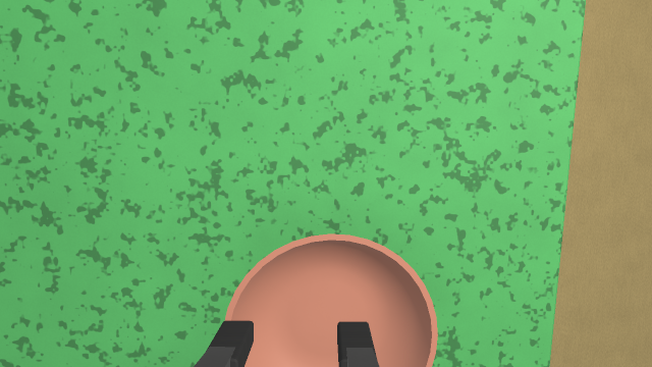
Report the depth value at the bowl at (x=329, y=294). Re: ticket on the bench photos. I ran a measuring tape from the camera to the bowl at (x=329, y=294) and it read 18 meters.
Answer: That 18 meters doesn't fit this picture. I'd estimate 0.223 meters.
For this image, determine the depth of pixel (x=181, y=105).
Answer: approximately 0.212 meters
